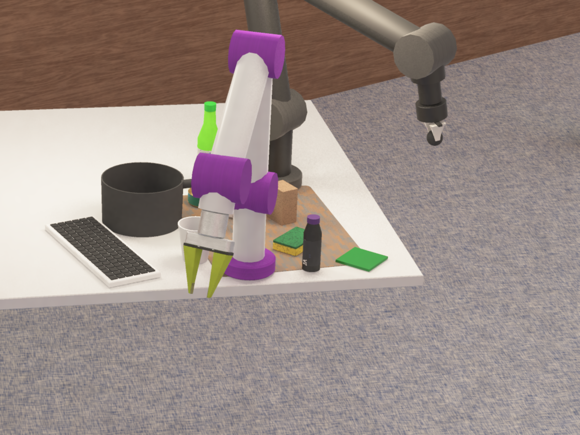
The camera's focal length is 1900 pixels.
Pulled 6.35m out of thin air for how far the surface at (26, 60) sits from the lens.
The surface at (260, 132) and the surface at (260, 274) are 0.34m apart.
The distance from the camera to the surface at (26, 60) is 7.08m.
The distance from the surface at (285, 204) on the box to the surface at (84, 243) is 0.51m.
